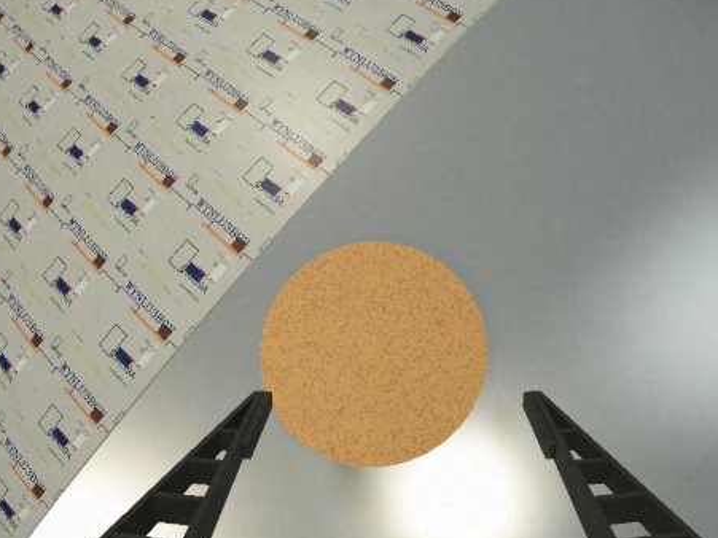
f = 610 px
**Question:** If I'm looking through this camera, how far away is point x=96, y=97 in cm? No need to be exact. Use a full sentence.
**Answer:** Point x=96, y=97 has a depth from the camera of 106 cm.

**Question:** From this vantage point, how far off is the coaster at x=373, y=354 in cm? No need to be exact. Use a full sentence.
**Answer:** The camera is separated from the coaster at x=373, y=354 by 24 cm.

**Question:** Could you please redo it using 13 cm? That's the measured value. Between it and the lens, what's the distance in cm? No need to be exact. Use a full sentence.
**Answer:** The camera is separated from the coaster at x=373, y=354 by 13 cm.

